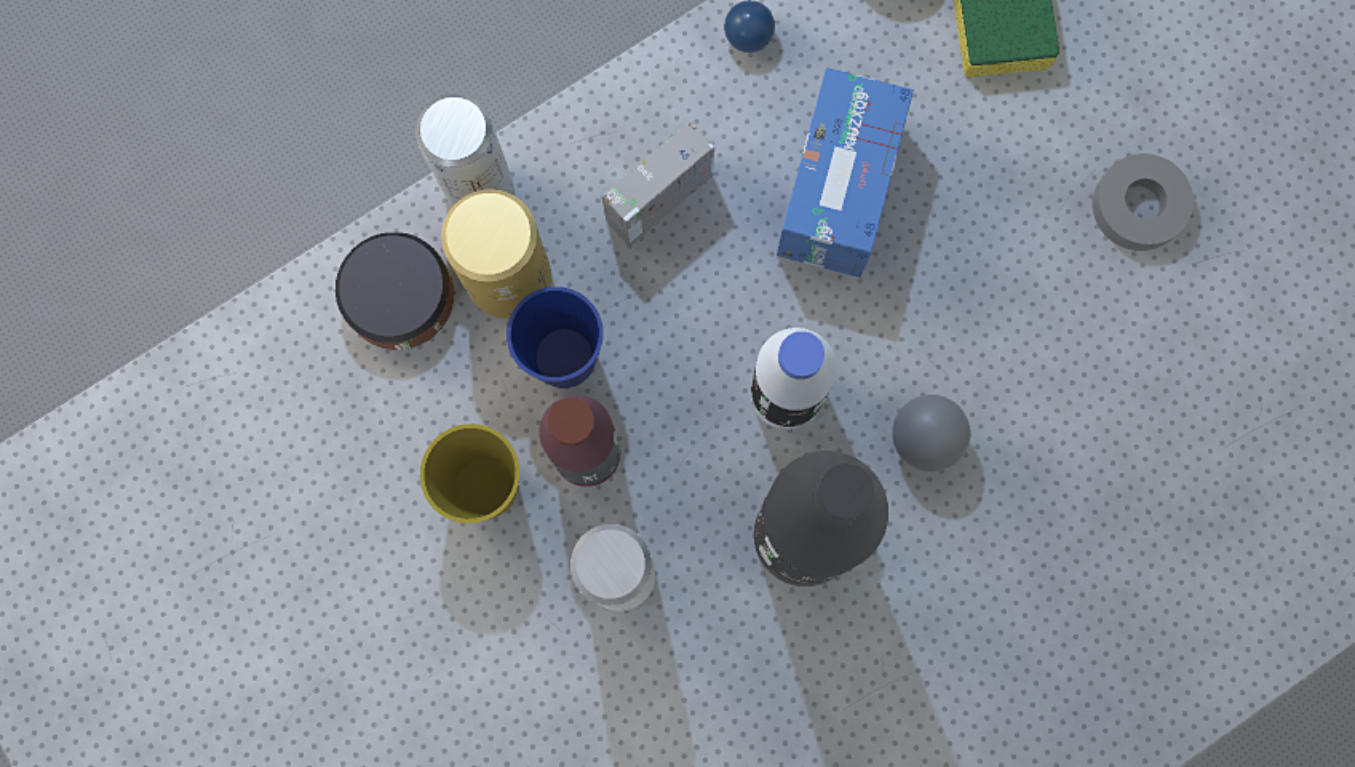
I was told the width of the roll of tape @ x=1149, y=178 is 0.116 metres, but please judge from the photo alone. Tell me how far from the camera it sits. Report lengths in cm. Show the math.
True size ≈ 7.7 cm
Endpoints: (1107, 236), (1176, 167)
Apparent size = √((1176 − 1107)² + (236 − 167)²) = 98 px
Focal length ≈ 1490 px
Distance from the camera = focal length × true size / apparent size = 1490 × 7.7 / 98 = 117.1 cm
